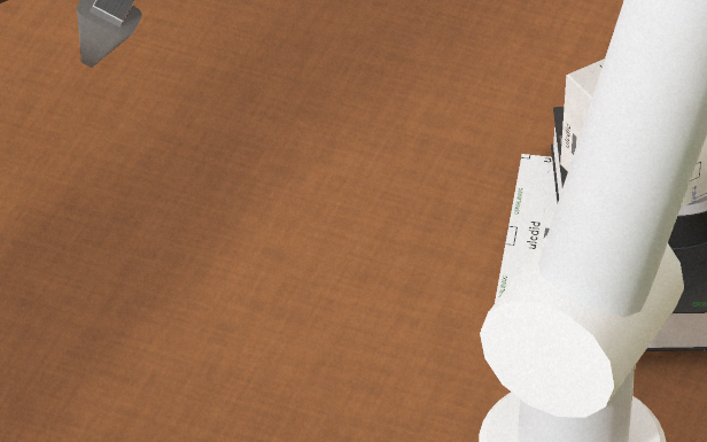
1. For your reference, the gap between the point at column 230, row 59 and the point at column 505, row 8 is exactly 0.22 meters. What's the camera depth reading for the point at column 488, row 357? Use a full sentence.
The camera is separated from the point at column 488, row 357 by 2.57 meters.
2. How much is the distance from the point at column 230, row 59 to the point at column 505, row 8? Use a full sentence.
Measured point to point, the point at column 230, row 59 and the point at column 505, row 8 are 0.22 meters apart.
